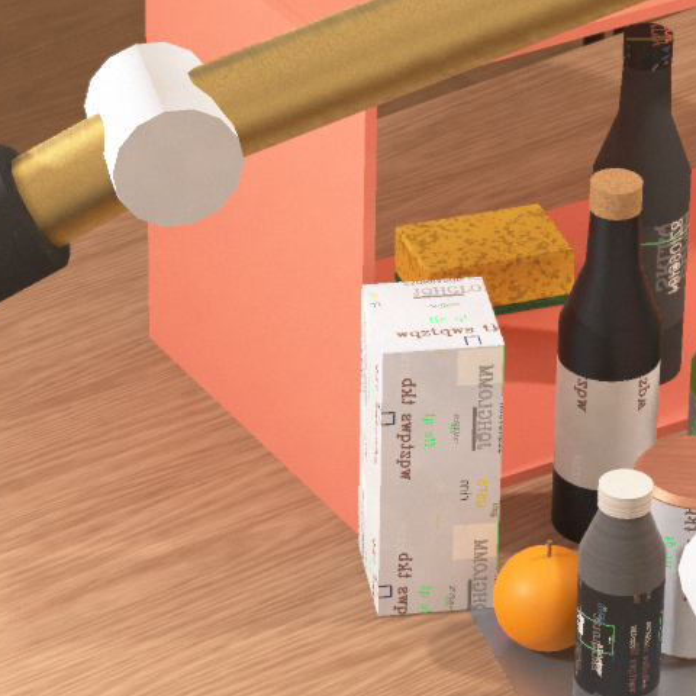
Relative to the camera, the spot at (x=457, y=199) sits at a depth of 10.7 feet.
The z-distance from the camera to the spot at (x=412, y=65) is 7.7 feet.
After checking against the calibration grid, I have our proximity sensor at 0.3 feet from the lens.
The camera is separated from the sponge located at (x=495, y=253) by 10.2 feet.
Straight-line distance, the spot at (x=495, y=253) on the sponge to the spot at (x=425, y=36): 2.6 feet.
